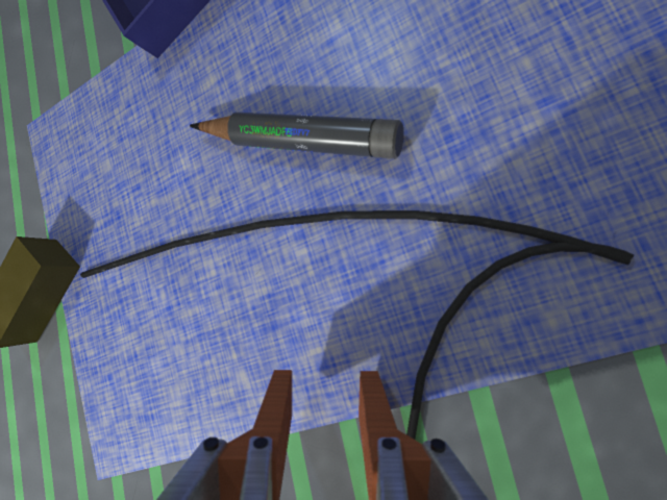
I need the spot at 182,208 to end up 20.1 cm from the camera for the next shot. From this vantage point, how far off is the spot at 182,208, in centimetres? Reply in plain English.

The range from the camera to the spot at 182,208 is 21.4 cm.

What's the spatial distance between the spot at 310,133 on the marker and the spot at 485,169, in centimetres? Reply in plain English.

The Euclidean distance from the spot at 310,133 on the marker to the spot at 485,169 measures 7.6 cm.

